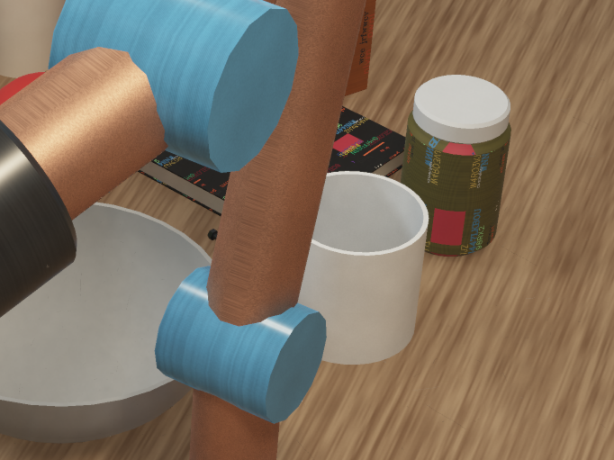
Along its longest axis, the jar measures 0.11 m.
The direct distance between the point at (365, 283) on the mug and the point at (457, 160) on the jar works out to 0.12 m.
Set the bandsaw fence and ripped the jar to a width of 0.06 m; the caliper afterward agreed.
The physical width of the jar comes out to 0.06 m.
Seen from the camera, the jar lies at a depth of 1.37 m.
